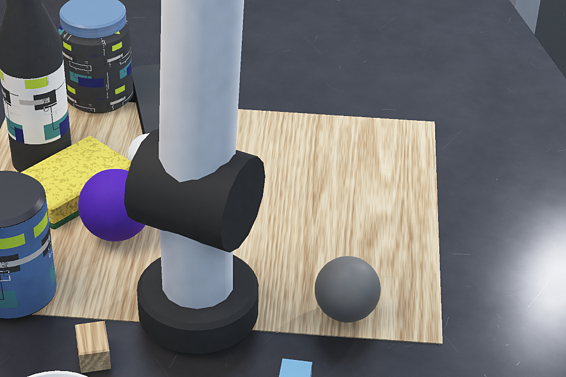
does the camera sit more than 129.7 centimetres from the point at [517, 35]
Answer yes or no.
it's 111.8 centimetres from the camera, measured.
no
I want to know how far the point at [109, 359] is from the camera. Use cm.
77.7
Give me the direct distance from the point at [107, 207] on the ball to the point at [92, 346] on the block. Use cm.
11.2
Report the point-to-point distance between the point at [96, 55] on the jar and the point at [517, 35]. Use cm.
39.2
